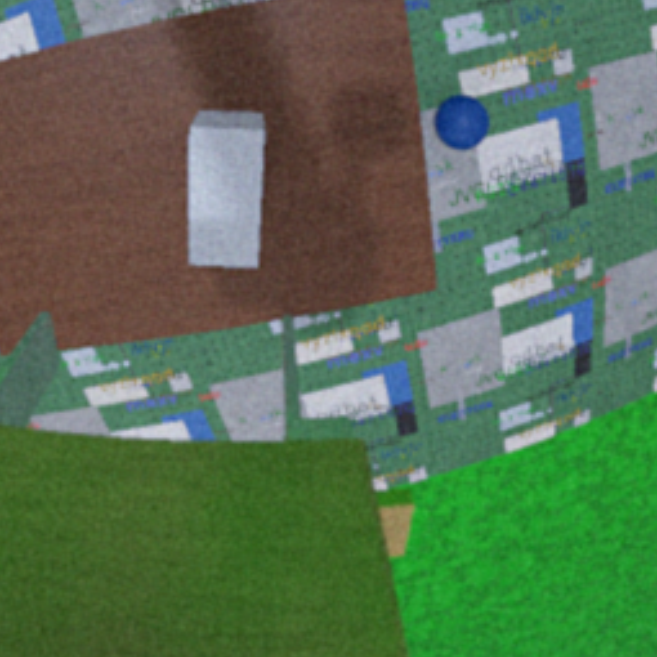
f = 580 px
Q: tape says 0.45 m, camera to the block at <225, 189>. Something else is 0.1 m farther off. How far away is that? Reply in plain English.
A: That comes to 0.55 m.
